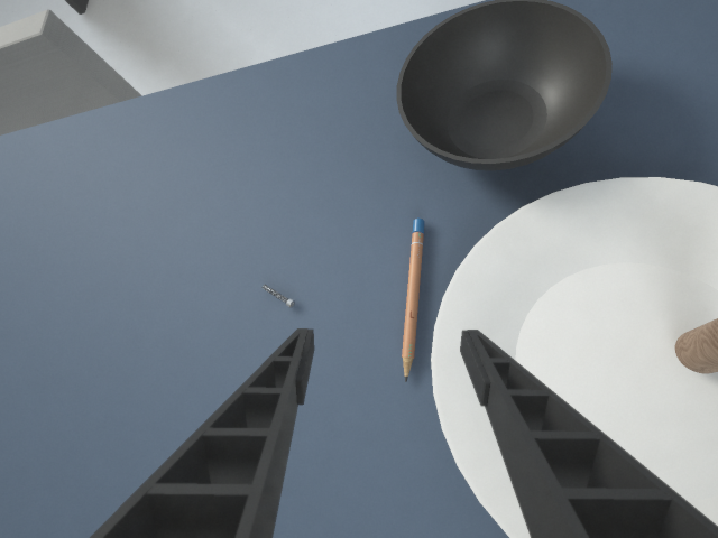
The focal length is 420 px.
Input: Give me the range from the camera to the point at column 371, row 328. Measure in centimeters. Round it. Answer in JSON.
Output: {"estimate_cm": 28}
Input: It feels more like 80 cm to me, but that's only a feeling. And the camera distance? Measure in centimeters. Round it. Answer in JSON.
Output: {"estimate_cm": 28}
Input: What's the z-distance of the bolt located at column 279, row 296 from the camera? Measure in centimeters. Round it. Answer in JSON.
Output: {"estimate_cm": 30}
